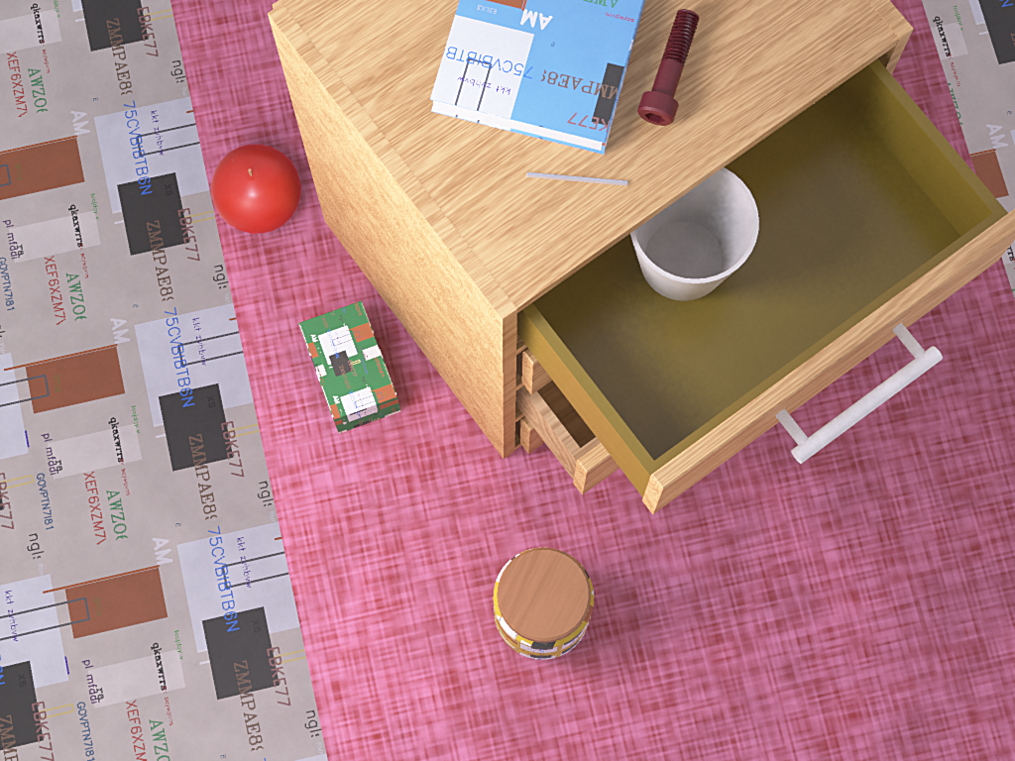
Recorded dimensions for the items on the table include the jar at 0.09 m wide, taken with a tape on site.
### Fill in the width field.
0.09 m.

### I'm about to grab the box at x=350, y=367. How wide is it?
0.06 m.

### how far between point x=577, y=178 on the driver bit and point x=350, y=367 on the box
0.48 m.

